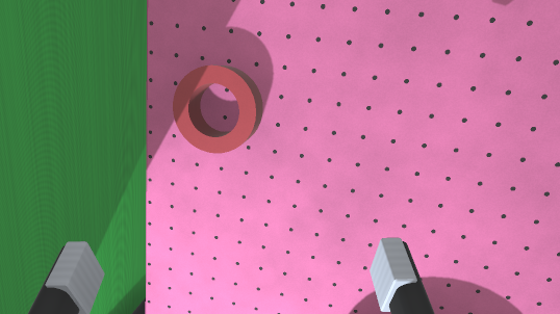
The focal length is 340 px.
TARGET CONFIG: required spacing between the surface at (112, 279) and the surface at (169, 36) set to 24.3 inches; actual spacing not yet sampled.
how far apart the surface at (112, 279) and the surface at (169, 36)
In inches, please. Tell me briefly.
17.7 inches
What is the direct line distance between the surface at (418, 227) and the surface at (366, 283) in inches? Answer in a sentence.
They're about 2.1 inches apart.
